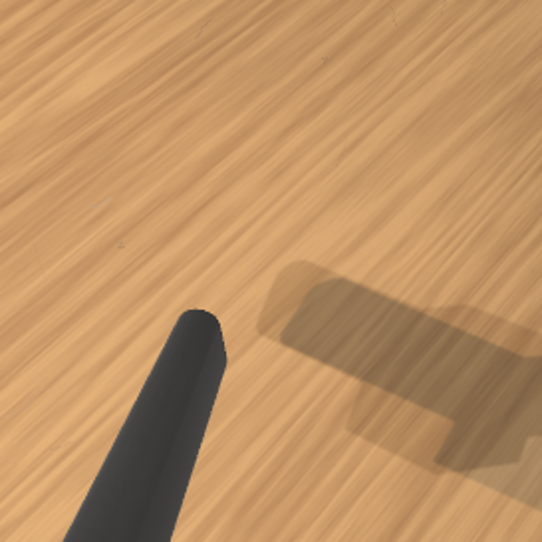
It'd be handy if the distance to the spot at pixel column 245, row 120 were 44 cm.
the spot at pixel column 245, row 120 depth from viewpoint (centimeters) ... 14
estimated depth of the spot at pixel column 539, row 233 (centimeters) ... 13
